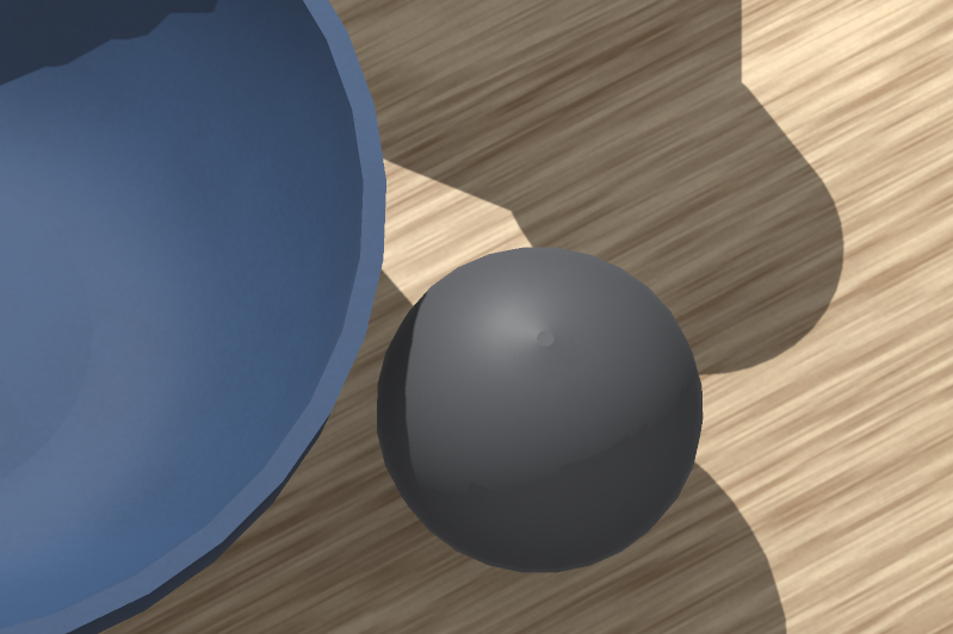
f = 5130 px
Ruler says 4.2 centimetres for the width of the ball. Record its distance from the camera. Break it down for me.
True size = 4.2 cm (as stated)
Edge pixels: (377, 410), (701, 410)
Apparent size = 701 − 377 = 324 px
Distance from the camera = focal length × true size / apparent size = 5130 × 4.2 / 324 = 66.5 cm
